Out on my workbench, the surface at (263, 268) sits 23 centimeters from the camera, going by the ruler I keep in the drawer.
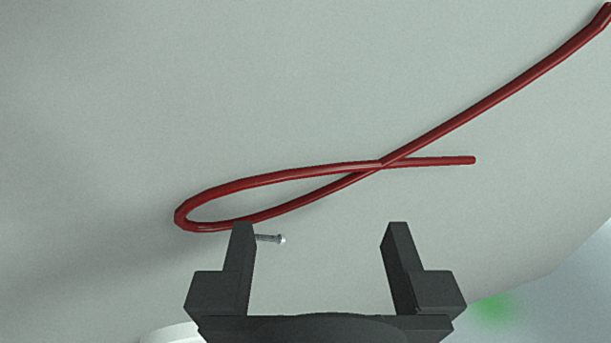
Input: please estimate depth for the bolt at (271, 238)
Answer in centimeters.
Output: 18
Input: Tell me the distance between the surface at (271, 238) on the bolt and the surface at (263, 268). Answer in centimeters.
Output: 7
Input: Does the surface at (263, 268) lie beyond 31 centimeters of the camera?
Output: No
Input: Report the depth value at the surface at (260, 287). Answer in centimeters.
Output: 27
